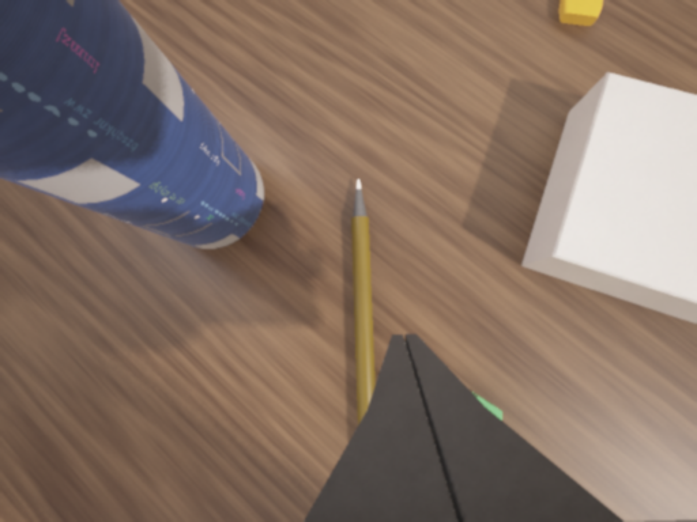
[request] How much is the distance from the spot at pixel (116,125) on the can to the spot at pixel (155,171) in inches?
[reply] 0.8 inches
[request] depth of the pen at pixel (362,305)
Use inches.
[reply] 6.3 inches
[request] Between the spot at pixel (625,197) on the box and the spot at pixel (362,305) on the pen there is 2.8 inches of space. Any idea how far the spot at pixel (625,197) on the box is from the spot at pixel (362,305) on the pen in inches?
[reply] 2.8 inches
